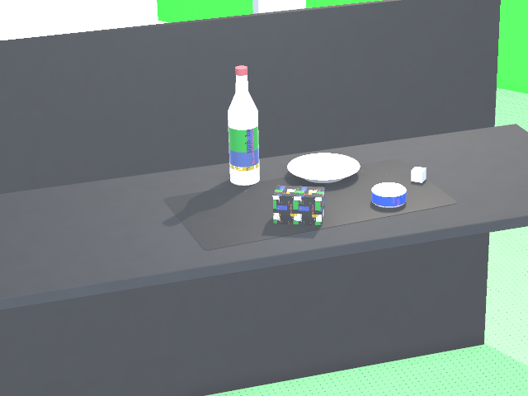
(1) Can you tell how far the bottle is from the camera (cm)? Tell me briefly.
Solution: The z-distance from the camera to the bottle is 325 centimeters.
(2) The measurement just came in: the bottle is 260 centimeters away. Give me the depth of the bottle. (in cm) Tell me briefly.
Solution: Seen from the camera, the bottle lies at a depth of 260 centimeters.
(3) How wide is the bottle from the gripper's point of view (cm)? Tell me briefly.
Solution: For the bottle, the width is 6 centimeters.
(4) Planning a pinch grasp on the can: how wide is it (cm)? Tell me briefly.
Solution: Measured across, the can comes to 7 centimeters.
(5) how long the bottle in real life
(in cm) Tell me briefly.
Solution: The overall length of the bottle works out to 25 centimeters.
